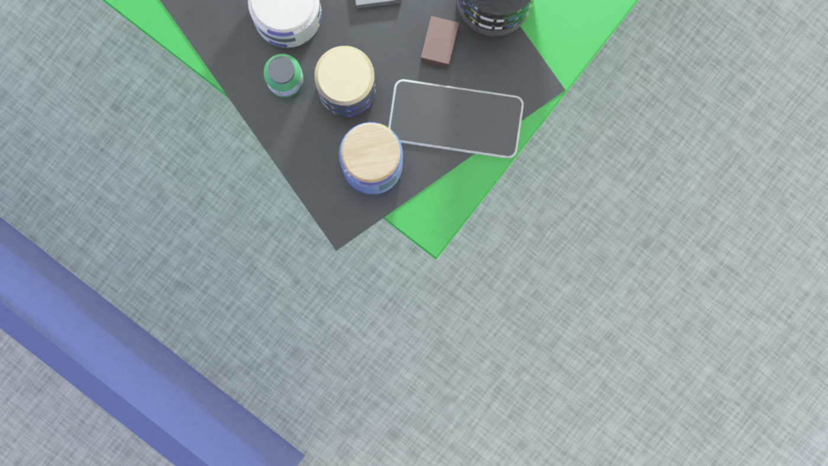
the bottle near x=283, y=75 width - 0.04 m.
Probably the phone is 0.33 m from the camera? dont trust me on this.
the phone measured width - 0.07 m.
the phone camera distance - 2.65 m.
